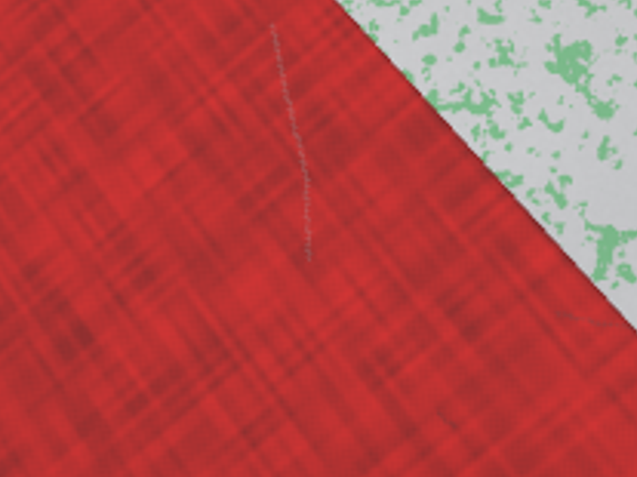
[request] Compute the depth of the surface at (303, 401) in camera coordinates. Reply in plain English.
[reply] The range from the camera to the surface at (303, 401) is 5.6 inches.
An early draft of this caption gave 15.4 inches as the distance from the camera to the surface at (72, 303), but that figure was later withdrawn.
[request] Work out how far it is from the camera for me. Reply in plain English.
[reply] The z-distance from the camera to the surface at (72, 303) is 5.9 inches.
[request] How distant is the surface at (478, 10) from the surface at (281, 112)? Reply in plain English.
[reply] As the crow flies, the surface at (281, 112) to the surface at (478, 10) is 1 inch.
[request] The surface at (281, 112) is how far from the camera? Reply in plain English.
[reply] The depth at the surface at (281, 112) is 5.7 inches.
